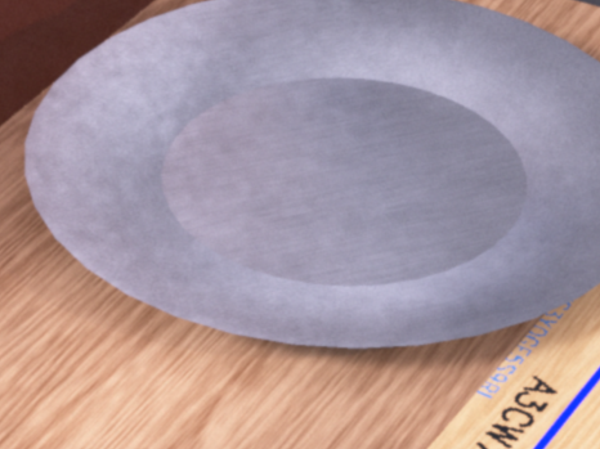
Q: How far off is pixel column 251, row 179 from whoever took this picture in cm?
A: 86.3
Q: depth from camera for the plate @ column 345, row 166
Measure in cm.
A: 87.1
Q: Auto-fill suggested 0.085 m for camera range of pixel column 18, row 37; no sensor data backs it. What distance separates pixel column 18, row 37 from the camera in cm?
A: 100.7
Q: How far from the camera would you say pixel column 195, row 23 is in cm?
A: 93.7
